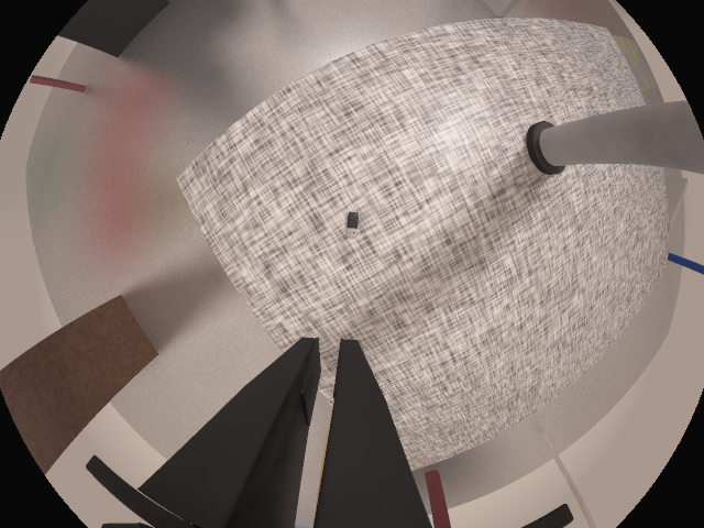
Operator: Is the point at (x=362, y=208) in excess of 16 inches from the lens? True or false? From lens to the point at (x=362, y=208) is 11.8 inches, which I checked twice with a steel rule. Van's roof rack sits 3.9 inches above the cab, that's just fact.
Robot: False
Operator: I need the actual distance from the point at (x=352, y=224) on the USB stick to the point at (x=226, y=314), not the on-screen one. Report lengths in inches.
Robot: 41.2 inches
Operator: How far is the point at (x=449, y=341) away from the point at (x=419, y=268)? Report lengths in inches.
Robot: 5.6 inches
